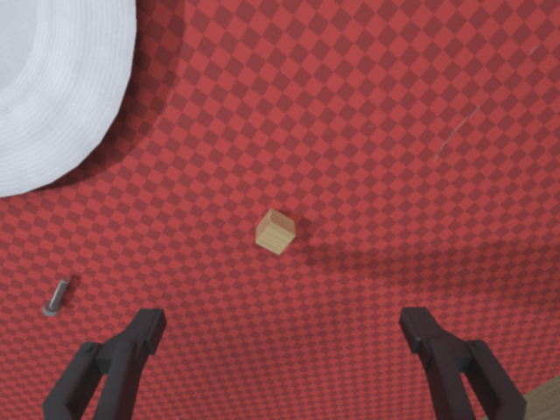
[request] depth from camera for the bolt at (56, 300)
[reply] 9.1 inches
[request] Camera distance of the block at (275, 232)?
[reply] 7.7 inches
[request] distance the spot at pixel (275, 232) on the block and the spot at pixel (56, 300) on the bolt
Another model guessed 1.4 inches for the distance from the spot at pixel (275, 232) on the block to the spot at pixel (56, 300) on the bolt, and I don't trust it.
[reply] 6.9 inches
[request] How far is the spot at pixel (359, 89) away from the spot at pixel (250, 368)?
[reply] 10.1 inches
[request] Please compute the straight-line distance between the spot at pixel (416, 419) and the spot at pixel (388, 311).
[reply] 7.1 inches
